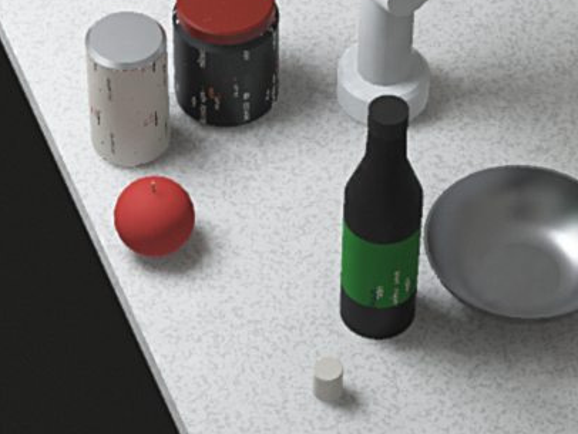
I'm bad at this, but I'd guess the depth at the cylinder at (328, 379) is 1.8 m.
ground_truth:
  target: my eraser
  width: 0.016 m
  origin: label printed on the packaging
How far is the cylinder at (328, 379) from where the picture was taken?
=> 2.06 m
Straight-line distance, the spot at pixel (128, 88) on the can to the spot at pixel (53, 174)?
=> 1.34 m
